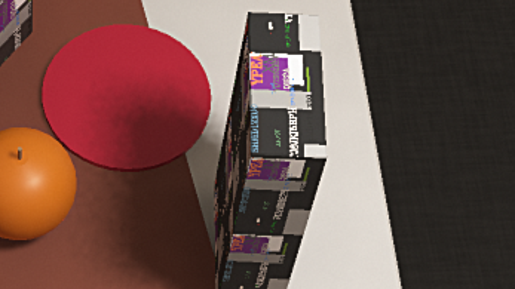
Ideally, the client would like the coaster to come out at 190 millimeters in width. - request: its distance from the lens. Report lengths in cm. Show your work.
Real size ≈ 10.1 cm
Endpoints: (42, 97), (210, 97)
Size in the image = 210 − 42 = 168 px
Focal length ≈ 1670 px
Depth = focal length × real size ÷ size in the image = 1670 × 10.1 ÷ 168 = 100.4 cm
